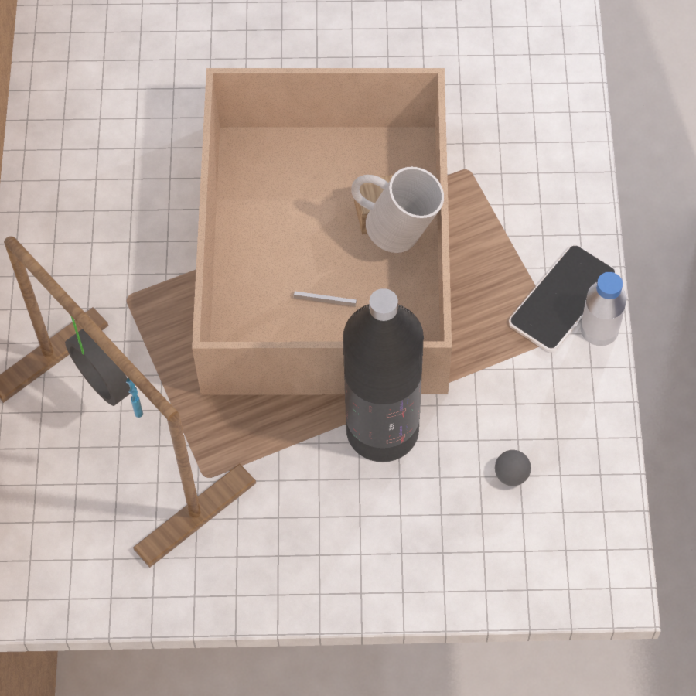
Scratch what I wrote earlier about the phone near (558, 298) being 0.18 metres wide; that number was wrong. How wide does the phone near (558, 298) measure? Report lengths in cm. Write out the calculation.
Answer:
Distance ≈ 225.0 cm
Edge pixels: (541, 281), (582, 314)
Apparent span = √((582 − 541)² + (314 − 281)²) = 53 px
Focal length ≈ 1810 px
Physical span = distance × apparent span / focal length = 225.0 × 53 / 1810 = 6.6 cm
